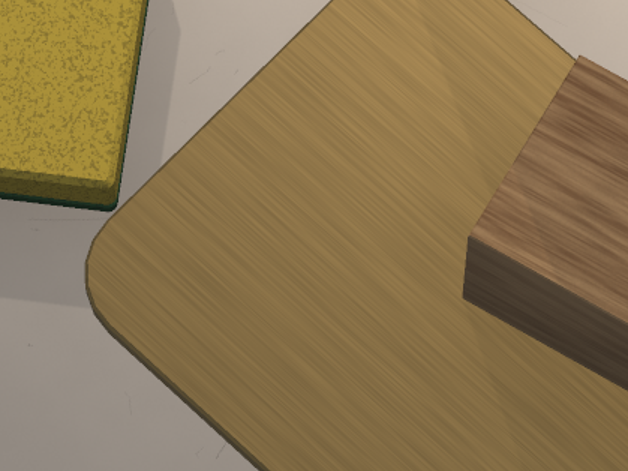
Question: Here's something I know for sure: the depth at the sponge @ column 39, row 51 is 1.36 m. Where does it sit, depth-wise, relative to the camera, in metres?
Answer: 1.36 m

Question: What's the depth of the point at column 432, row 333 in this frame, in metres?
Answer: 1.27 m

